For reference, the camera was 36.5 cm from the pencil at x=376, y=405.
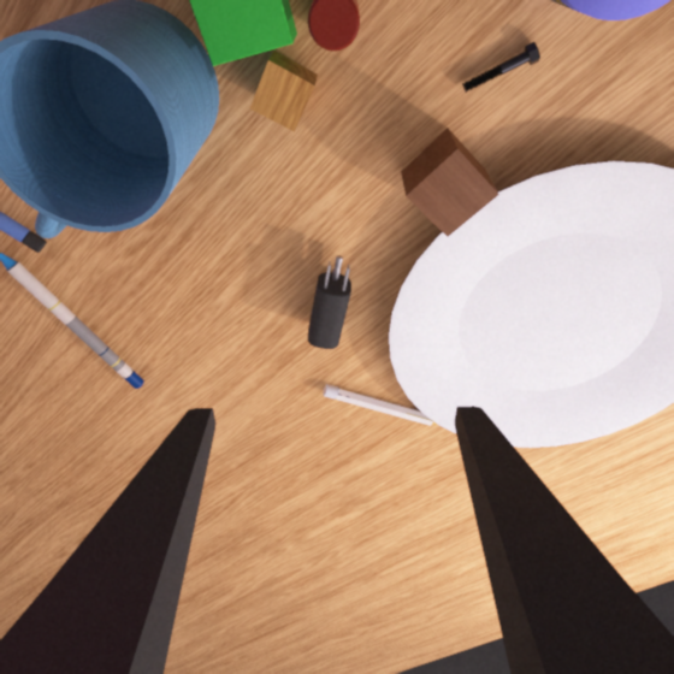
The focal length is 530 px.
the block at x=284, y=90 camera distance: 22.7 cm
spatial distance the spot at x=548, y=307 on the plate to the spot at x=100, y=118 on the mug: 26.4 cm
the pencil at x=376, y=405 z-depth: 36.5 cm
